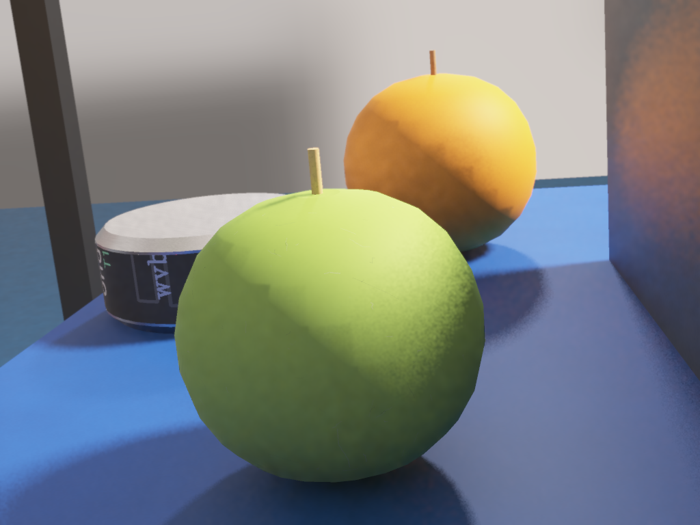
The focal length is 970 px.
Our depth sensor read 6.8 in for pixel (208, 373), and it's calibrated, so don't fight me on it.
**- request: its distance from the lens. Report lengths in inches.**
6.8 in

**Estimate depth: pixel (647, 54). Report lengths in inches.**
10 in

